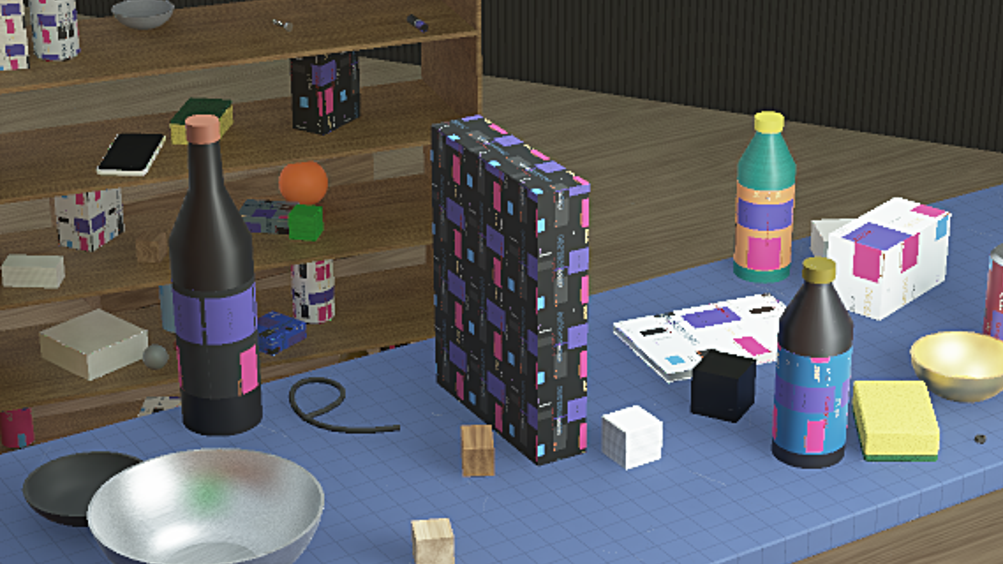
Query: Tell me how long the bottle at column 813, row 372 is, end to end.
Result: 0.2 m
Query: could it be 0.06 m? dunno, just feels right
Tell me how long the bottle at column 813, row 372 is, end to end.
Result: 0.2 m
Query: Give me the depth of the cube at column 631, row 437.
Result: 2.06 m
